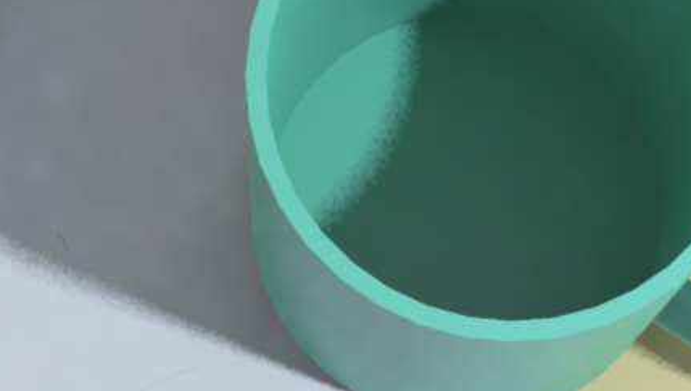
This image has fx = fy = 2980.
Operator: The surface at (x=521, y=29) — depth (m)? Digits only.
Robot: 0.559
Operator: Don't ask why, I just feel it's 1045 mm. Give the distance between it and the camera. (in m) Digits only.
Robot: 0.559
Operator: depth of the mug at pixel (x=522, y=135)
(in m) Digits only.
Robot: 0.555
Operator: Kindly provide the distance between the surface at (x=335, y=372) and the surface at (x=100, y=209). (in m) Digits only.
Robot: 0.055
